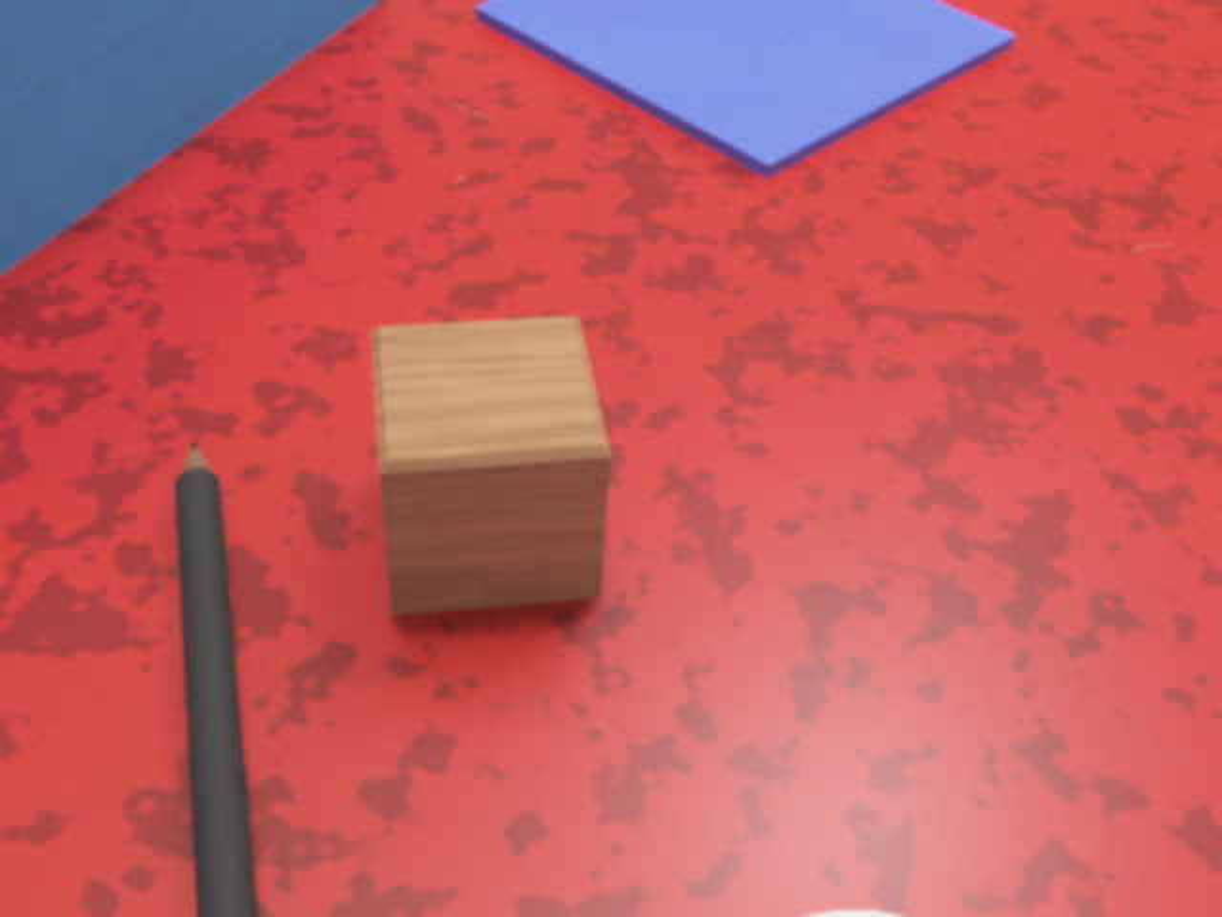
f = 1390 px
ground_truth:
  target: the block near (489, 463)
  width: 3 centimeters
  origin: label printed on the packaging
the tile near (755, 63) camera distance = 32 centimeters
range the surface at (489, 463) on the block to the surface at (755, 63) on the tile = 17 centimeters
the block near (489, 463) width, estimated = 3 centimeters
